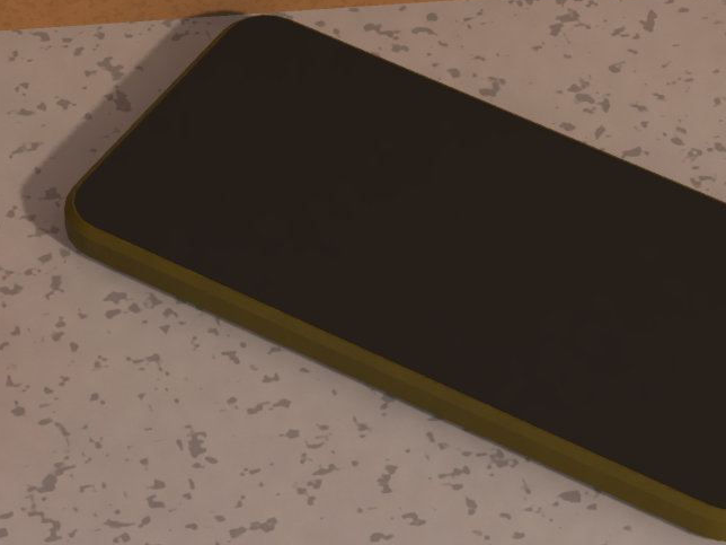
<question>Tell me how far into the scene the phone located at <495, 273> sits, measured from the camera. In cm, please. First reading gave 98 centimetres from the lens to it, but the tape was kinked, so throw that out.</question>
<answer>Approx. 70.6 centimetres</answer>
